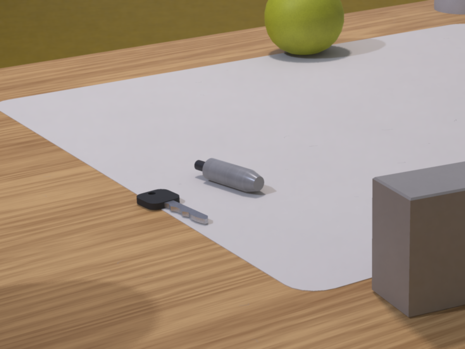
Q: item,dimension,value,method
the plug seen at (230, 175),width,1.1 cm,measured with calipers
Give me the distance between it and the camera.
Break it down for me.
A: True span ~ 1.1 cm (given)
Opposite edges: (225, 185), (232, 163)
Span in the image = sqrt((232 - 225)**2 + (185 - 163)**2) = 23 px
Focal length ~ 1170 px
Depth = focal length * true span / span in the image = 1170 * 1.1 / 23 = 56.0 cm
